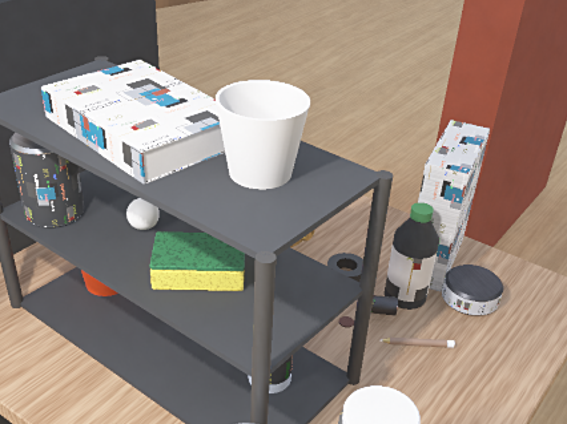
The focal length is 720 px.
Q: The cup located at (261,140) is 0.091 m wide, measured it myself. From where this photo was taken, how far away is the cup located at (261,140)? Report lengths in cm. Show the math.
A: Real size = 9.1 cm (from the question)
Edge pixels: (222, 134), (301, 134)
Apparent size = 301 - 222 = 79 px
Distance = focal length * real size / apparent size = 720 * 9.1 / 79 = 82.9 cm
